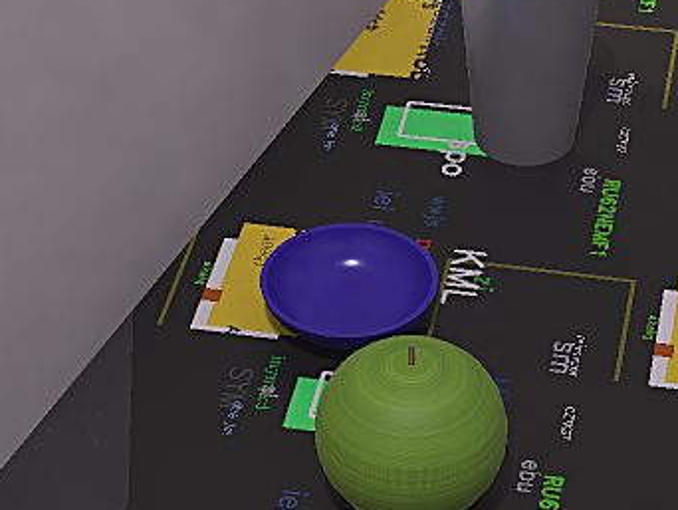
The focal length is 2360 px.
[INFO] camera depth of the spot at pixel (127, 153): 1070 millimeters
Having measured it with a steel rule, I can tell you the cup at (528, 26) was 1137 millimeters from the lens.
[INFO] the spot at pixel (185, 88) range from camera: 1107 millimeters
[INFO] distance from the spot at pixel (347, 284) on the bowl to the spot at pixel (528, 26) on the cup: 151 millimeters
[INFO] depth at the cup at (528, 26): 1137 millimeters
